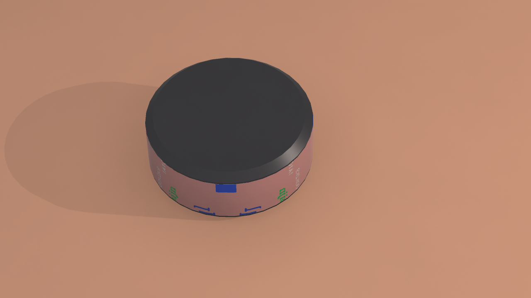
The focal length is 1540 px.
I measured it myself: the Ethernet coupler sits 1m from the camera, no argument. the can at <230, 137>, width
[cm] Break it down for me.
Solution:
Depth ≈ 77.2 cm
Endpoints: (146, 137), (312, 137)
Apparent size = 312 - 146 = 166 px
True size = depth * apparent size / focal length = 77.2 * 166 / 1540 = 8.3 cm
